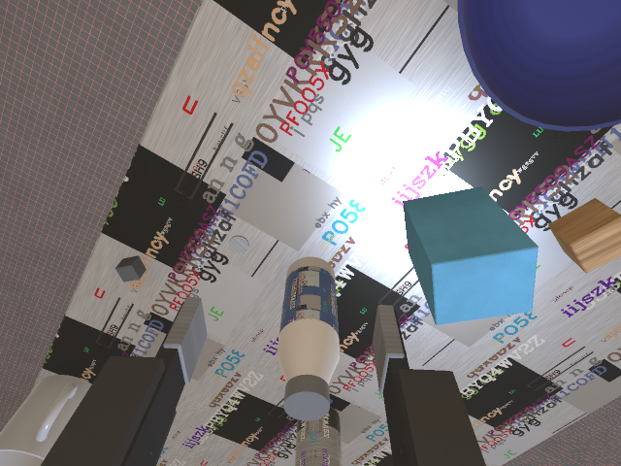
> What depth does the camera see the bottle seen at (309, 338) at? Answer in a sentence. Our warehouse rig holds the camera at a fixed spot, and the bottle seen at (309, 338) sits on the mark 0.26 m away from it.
That's 0.26 m.
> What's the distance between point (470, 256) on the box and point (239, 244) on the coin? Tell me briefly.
Straight line: 0.195 m.
